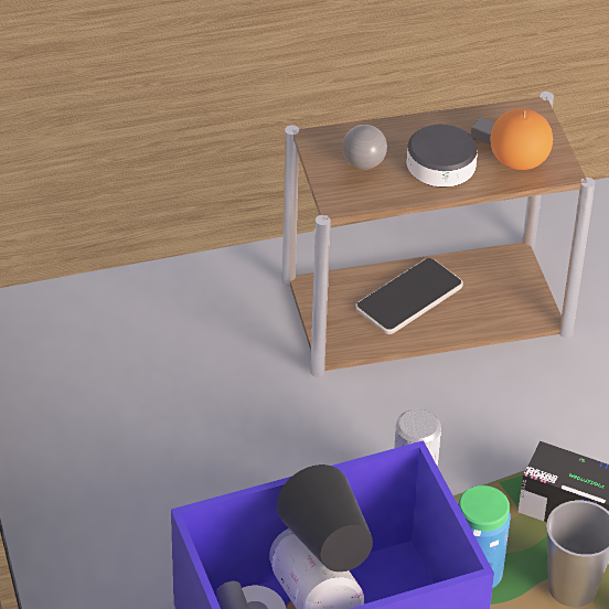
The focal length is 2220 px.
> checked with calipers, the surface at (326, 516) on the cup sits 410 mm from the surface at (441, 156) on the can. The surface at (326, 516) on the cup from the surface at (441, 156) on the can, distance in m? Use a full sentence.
A string stretched from the surface at (326, 516) on the cup to the surface at (441, 156) on the can would measure 0.41 metres.
